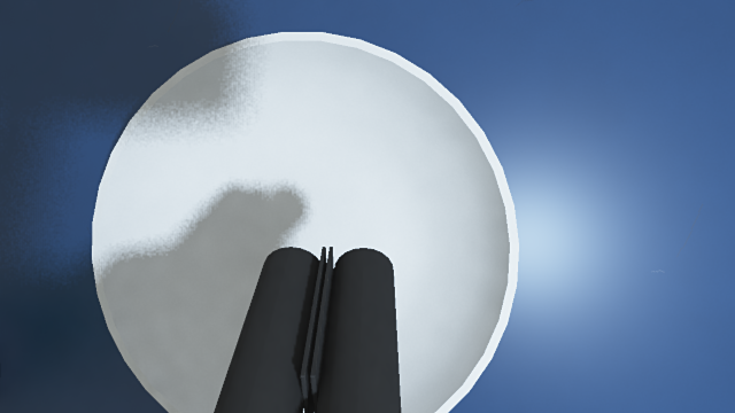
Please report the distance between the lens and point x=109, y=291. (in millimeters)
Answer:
~169mm
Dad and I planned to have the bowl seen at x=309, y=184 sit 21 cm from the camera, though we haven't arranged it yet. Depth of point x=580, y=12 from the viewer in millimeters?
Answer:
~182mm
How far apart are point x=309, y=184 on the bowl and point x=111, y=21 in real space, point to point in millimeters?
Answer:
~118mm
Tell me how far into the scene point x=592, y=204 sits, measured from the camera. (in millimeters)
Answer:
~185mm
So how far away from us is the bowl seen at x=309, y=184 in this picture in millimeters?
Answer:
~192mm
